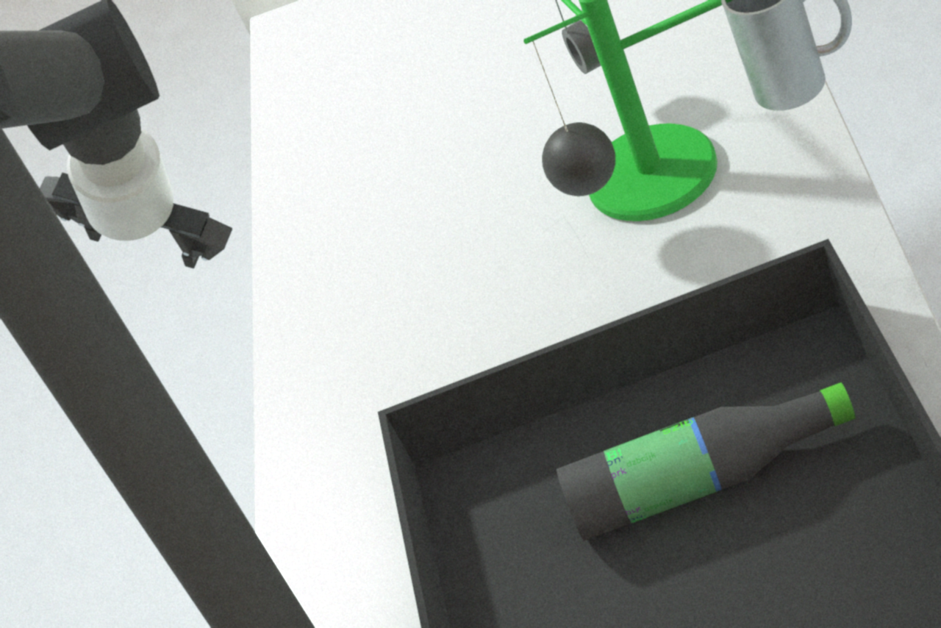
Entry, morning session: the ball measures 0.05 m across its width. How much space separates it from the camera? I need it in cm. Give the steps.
Physical size: about 5.0 cm (your figure)
Edges: (542, 159), (615, 159)
Size in pixels = 615 - 542 = 73 px
Focal length: about 1620 px
Distance from the camera = focal length * physical size / size in pixels = 1620 * 5.0 / 73 = 111.0 cm
